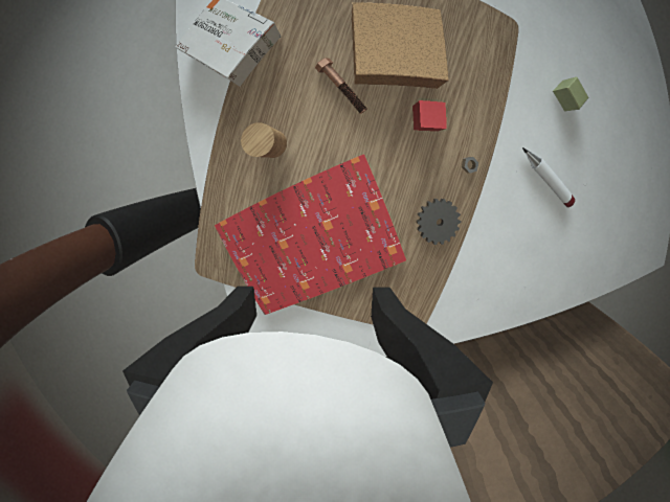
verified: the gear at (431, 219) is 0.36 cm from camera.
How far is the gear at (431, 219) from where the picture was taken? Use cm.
0.36 cm can't be right. It looks like about 27.5 cm.
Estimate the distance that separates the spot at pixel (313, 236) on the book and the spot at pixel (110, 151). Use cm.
129.6 cm
